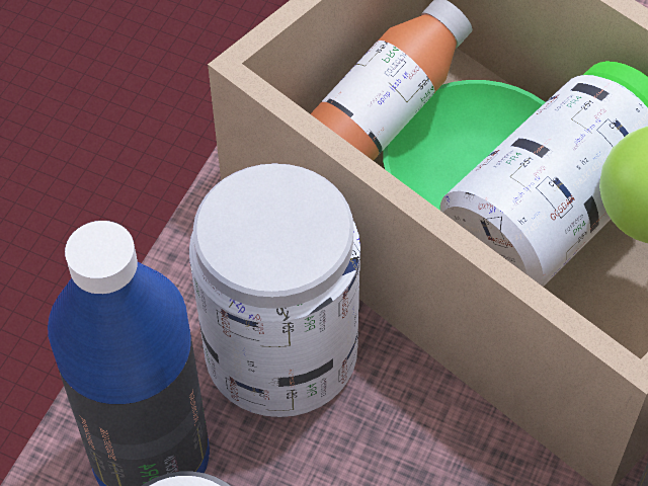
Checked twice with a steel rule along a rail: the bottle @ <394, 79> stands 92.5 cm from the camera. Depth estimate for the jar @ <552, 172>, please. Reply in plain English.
The jar @ <552, 172> sits 84.7 cm from the camera.
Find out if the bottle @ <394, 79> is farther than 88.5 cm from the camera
Yes.
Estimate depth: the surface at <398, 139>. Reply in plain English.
The depth of the surface at <398, 139> is 97.2 cm.
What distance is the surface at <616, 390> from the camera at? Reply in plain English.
Measured from the camera, the surface at <616, 390> is 77 cm away.
